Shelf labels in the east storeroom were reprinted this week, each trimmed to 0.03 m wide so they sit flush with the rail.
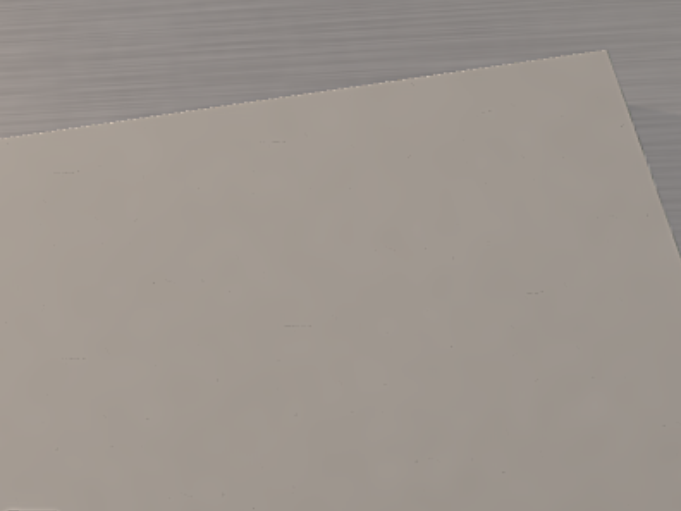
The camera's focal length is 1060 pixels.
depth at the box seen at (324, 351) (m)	0.248
